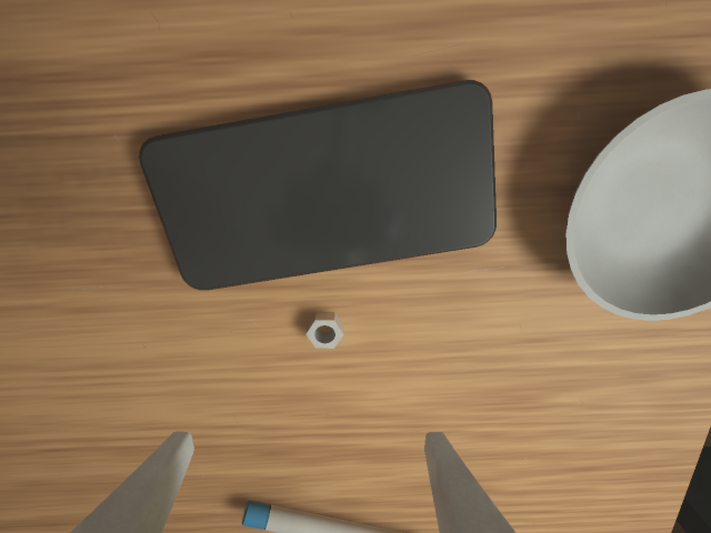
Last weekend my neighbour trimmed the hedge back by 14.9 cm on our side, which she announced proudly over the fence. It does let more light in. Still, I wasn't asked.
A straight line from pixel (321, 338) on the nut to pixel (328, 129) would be 10.1 cm long.
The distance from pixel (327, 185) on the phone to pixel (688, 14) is 15.6 cm.
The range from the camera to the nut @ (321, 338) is 20.9 cm.
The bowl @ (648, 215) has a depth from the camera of 18.7 cm.
